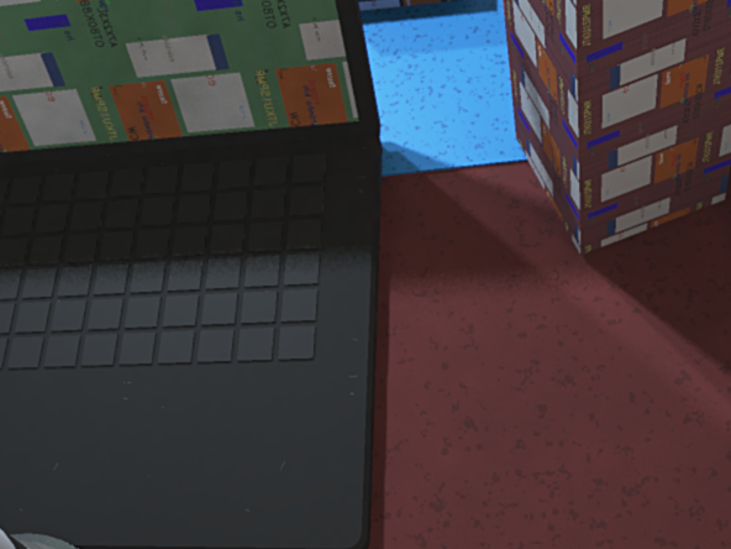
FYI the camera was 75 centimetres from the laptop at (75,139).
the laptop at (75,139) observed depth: 75 centimetres
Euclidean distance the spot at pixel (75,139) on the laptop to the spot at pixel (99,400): 19 centimetres
